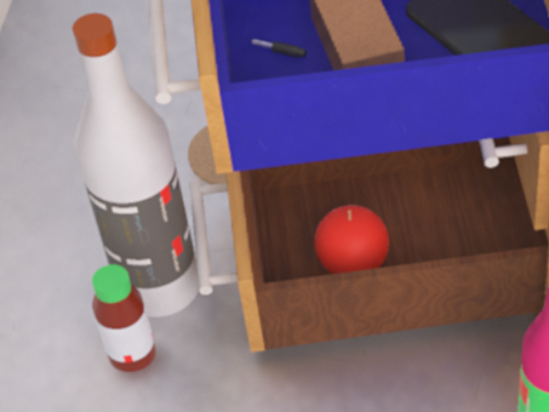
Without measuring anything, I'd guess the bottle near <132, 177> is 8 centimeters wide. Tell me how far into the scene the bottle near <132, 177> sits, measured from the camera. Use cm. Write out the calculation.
Real span ~ 7.4 cm
Edges: (84, 177), (172, 151)
Span in the image = sqrt((172 - 84)**2 + (177 - 151)**2) = 92 px
Focal length ~ 1460 px
Distance from the camera = focal length * real span / span in the image = 1460 * 7.4 / 92 = 117.4 cm
